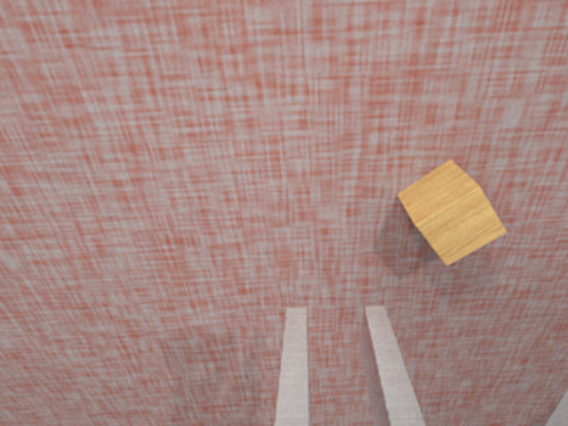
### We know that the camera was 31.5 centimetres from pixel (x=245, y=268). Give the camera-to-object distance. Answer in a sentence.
The depth is 31.5 centimetres.

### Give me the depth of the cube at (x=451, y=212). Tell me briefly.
22 centimetres from the camera.

